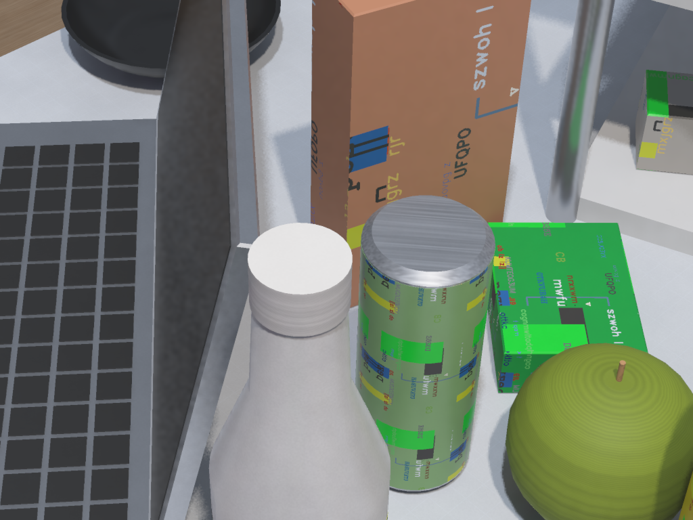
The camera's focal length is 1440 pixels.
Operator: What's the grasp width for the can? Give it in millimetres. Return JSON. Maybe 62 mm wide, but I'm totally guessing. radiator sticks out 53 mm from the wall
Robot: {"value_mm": 52}
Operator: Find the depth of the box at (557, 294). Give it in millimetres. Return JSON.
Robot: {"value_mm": 695}
